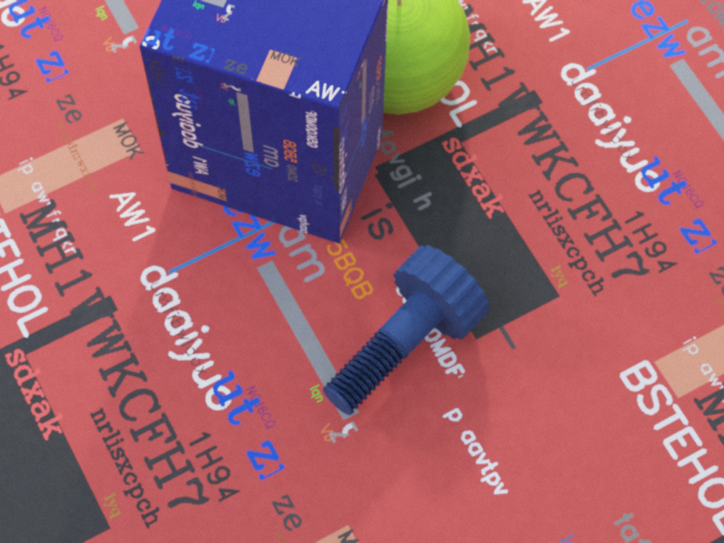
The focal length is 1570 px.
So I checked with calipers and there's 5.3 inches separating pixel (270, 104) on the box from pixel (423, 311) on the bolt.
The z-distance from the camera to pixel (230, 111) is 28.8 inches.
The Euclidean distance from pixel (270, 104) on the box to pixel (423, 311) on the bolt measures 5.3 inches.
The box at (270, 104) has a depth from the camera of 28 inches.
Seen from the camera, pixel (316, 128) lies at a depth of 28.2 inches.
